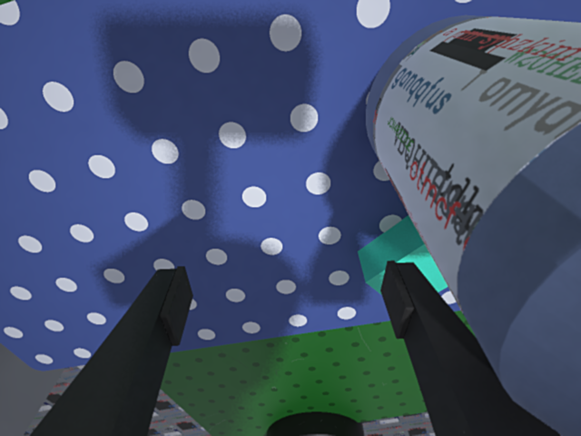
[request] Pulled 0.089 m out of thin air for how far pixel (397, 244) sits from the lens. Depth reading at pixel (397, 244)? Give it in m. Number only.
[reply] 0.151
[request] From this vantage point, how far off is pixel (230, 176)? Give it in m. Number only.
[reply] 0.146
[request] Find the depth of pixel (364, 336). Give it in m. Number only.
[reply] 0.212
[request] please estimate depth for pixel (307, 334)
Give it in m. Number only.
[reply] 0.212
